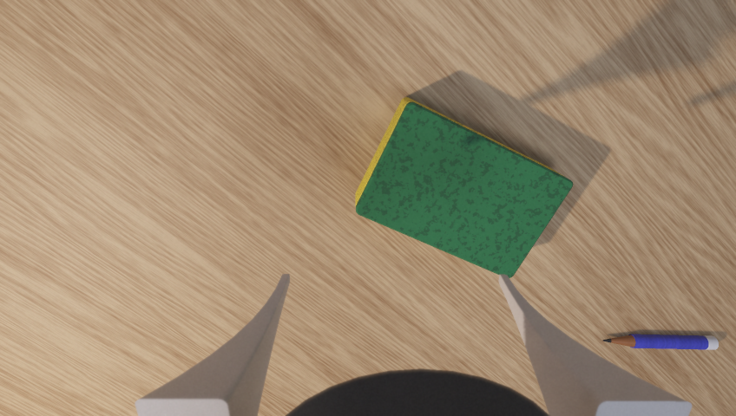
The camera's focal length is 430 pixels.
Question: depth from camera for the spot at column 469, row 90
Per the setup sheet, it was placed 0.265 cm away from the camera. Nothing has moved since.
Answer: About 0.265 meters, going by the photo. Is 0.265 cm a typo?

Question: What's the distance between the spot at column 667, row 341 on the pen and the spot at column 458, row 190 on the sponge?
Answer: 0.218 meters

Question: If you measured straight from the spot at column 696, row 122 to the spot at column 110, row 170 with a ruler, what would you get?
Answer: 0.375 meters

